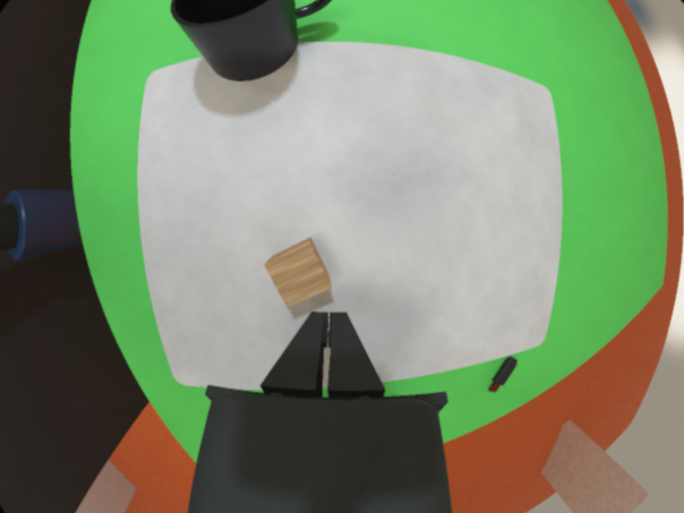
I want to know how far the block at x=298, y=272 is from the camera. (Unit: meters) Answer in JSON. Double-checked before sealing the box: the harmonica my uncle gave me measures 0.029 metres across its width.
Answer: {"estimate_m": 0.168}
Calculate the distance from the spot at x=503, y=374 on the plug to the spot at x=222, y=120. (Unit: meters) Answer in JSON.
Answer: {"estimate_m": 0.366}
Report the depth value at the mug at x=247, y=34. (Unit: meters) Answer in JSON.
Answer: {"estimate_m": 0.112}
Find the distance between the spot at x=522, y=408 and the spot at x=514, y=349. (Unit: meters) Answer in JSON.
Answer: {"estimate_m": 1.544}
